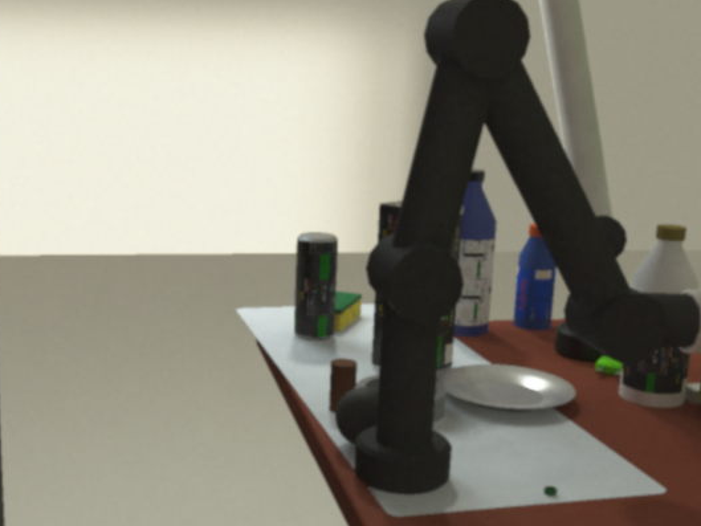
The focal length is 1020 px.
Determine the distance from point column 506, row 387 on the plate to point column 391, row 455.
They're about 32.1 cm apart.
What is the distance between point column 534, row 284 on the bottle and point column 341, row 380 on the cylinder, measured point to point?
Somewhere around 44.7 cm.
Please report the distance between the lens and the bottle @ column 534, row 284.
Maybe 140 cm.
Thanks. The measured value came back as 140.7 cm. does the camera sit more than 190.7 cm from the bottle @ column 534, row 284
Nope
